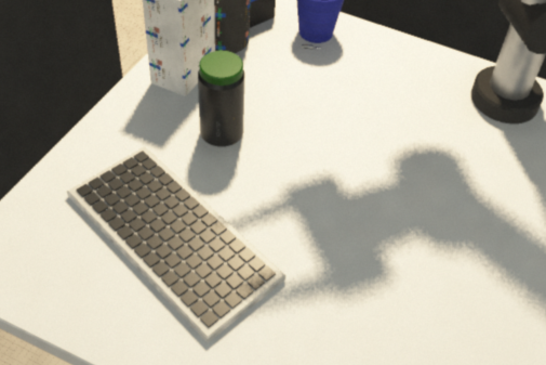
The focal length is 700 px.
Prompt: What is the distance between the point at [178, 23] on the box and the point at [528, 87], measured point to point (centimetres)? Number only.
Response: 56.1

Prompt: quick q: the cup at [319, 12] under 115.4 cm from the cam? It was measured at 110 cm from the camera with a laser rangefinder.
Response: yes

